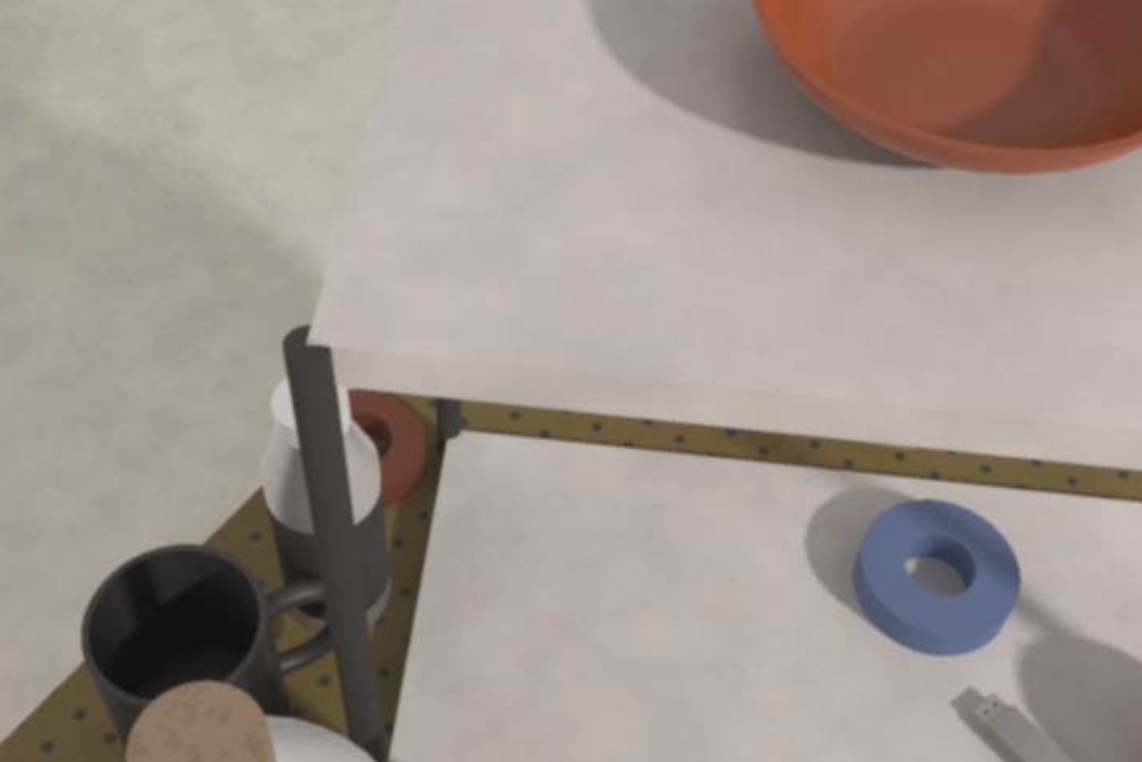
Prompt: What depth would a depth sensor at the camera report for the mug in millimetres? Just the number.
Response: 650

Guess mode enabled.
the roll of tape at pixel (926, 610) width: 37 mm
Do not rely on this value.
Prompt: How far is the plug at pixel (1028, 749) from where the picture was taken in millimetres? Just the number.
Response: 615

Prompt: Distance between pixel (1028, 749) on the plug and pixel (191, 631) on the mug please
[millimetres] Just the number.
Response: 364

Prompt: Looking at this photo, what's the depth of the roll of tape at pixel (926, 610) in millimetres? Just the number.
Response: 646

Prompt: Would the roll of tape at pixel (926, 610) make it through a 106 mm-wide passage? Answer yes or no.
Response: Yes

